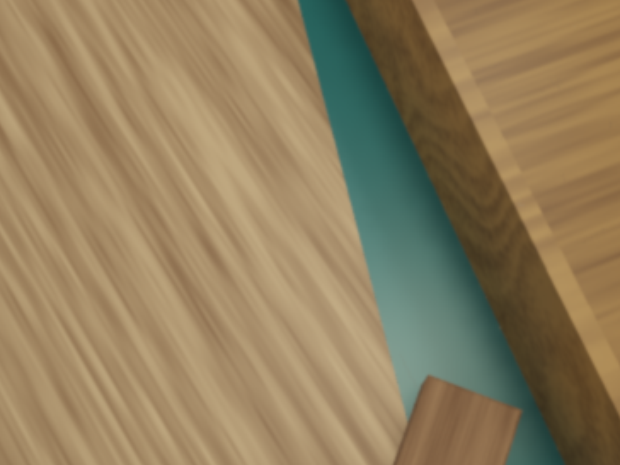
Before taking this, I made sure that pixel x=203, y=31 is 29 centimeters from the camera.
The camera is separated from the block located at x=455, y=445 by 22.1 centimeters.
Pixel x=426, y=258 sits 26 centimeters from the camera.
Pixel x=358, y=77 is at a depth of 28.3 centimeters.
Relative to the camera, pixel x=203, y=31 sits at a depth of 29 centimeters.
